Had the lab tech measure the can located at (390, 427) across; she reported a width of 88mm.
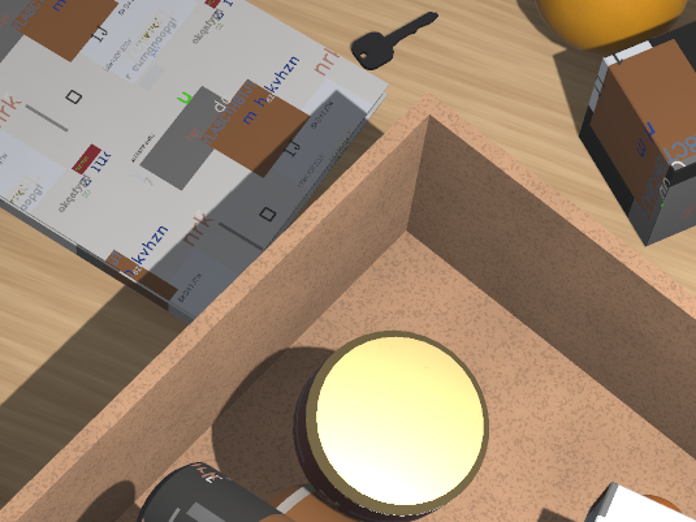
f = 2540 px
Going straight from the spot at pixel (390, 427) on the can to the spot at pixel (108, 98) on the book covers 272mm.
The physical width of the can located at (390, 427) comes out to 88mm.
